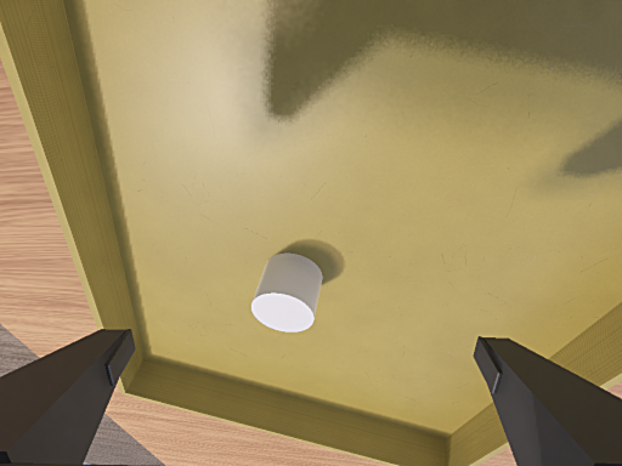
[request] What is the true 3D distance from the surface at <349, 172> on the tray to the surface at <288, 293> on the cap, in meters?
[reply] 0.057 m
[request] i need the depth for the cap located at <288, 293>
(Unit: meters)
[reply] 0.17 m
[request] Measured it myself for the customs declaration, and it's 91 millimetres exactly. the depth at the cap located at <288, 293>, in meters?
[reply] 0.091 m
